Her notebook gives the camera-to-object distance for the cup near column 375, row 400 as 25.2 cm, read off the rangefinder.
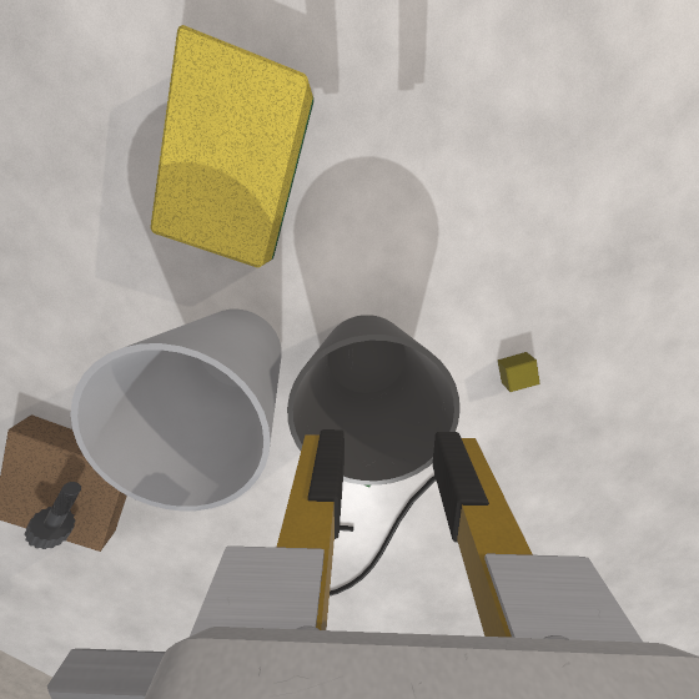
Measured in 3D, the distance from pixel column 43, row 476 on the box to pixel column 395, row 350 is 27 cm.
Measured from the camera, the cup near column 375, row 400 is 25.2 cm away.
